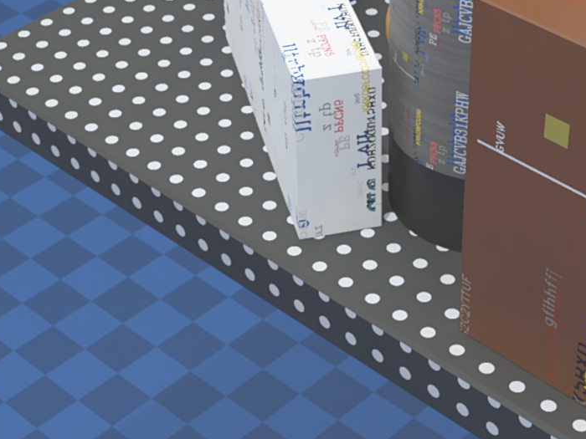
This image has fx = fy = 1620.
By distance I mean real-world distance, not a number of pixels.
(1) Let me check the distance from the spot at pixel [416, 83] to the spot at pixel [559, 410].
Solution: ~0.143 m
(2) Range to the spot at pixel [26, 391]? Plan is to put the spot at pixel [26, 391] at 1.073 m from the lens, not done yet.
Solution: ~1.568 m
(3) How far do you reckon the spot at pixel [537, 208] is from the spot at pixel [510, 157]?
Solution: ~0.021 m
